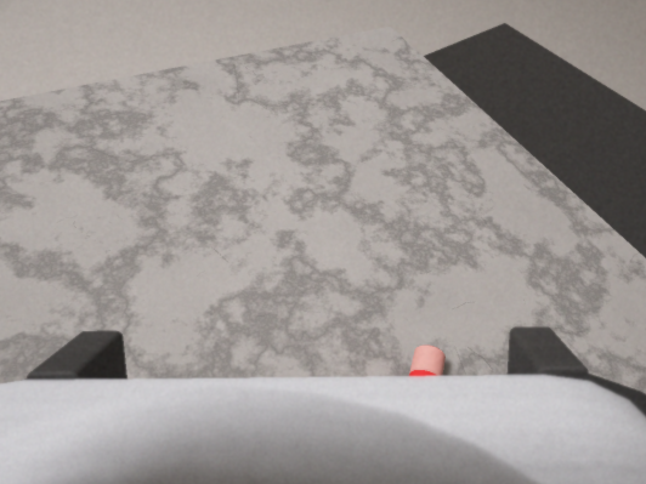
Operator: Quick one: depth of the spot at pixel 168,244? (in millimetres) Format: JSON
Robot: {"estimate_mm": 296}
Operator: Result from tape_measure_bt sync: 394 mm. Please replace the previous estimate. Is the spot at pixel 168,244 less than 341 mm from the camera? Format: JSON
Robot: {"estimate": false}
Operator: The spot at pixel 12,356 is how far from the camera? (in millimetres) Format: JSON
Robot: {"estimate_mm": 332}
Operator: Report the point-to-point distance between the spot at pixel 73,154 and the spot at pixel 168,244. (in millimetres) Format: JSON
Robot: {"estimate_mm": 122}
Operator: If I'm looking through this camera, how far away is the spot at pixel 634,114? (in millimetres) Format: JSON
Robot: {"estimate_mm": 581}
